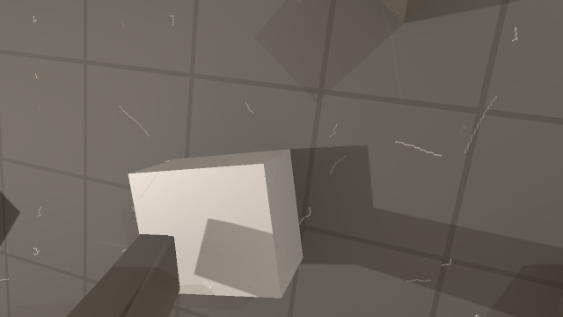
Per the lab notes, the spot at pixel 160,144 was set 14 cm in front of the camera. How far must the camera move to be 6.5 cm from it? Going by the figure you gave, it's 7.5 cm.
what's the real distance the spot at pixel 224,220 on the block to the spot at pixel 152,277 I get 2.8 cm.
